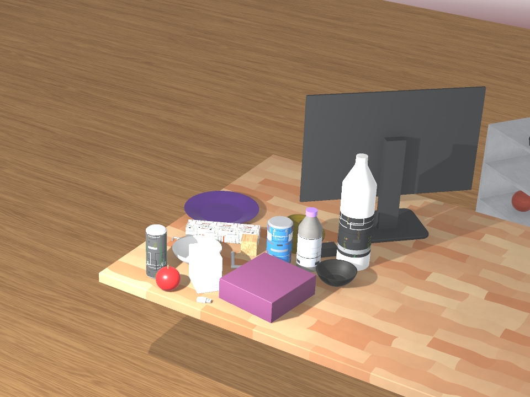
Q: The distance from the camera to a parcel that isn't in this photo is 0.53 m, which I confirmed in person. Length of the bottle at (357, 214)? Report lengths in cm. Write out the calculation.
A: Distance from the camera ≈ 269.5 cm
Edges: (352, 263), (362, 153)
Span in pixels = sqrt((362 - 352)^2 + (263 - 153)^2) = 110 px
Focal length ≈ 1060 px
Real span = distance from the camera * span in pixels / focal length = 269.5 * 110 / 1060 = 28.0 cm
